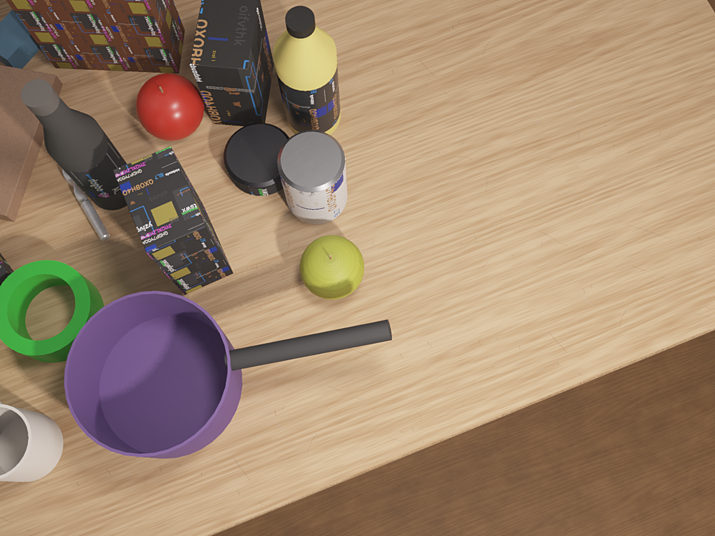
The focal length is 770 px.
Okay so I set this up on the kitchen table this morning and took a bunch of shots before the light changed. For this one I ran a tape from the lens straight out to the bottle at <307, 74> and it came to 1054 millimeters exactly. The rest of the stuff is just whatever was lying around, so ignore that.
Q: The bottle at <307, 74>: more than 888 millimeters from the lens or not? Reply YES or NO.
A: YES
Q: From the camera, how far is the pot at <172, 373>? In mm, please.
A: 1128 millimeters
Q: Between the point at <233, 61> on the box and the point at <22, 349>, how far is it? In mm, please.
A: 503 millimeters
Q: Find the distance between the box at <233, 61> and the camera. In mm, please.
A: 1077 millimeters
